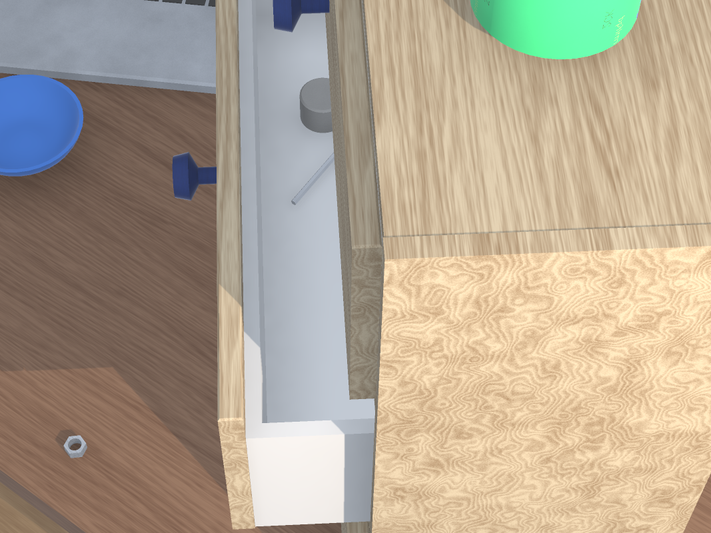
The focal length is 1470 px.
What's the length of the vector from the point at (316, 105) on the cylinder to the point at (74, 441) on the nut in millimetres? 276 mm
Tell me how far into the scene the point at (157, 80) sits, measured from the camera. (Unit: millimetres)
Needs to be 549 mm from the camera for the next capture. 1146 mm
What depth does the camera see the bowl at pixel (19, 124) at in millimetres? 1127 mm
